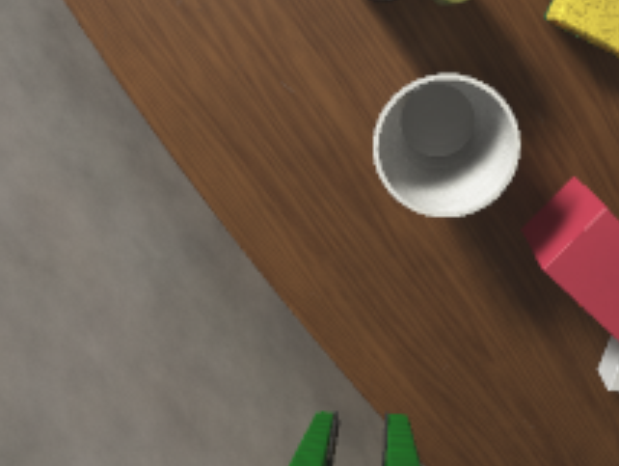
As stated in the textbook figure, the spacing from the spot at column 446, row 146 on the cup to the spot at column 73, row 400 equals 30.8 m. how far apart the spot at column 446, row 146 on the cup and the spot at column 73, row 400 That 30.8 m doesn't fit this picture. I'd estimate 30.8 centimetres.
